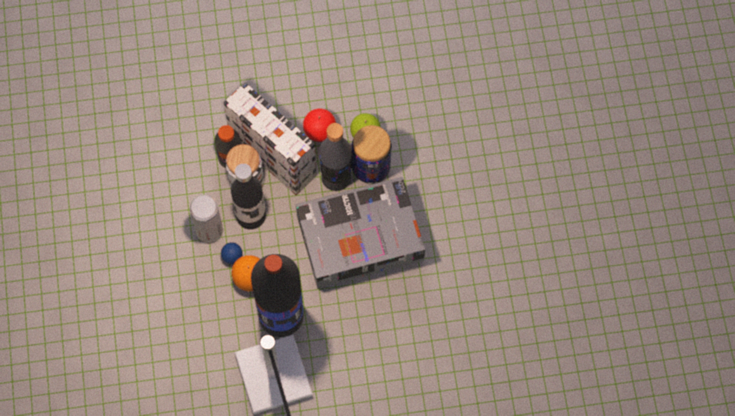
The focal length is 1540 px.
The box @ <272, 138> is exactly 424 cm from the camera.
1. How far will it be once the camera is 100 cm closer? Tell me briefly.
It works out to 324 cm.
